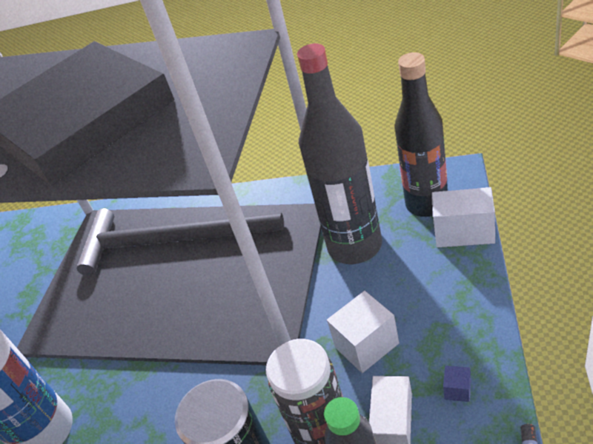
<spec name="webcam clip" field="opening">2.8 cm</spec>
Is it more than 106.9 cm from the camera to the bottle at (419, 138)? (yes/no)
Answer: no
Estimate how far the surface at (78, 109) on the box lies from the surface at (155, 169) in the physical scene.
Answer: ~11.3 cm
